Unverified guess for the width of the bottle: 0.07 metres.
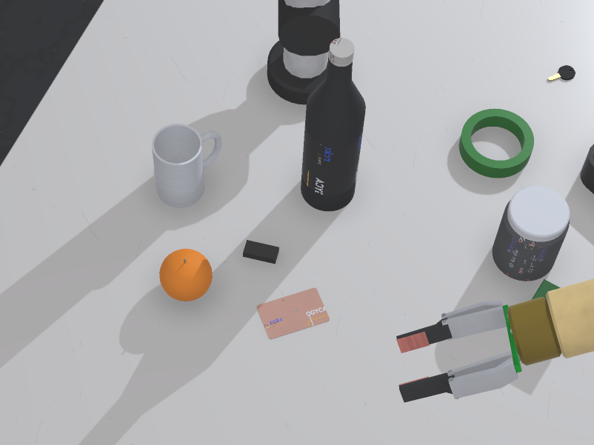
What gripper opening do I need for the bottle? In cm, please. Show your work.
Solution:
Distance ≈ 169.3 cm
Endpoints: (305, 121), (362, 127)
Size in pixels = √((362 - 305)² + (127 - 121)²) = 57 px
Focal length ≈ 1330 px
Physical size = distance · size in pixels / focal length = 169.3 · 57 / 1330 = 7.3 cm
